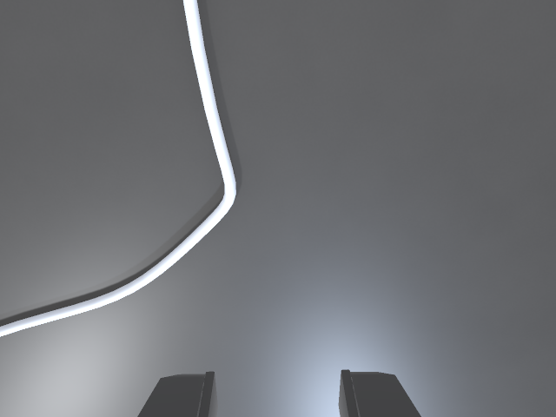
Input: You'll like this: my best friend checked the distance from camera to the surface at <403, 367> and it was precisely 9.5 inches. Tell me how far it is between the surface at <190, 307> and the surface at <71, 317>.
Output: I get 2.4 inches.
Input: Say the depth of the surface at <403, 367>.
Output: It's 9.5 inches away.
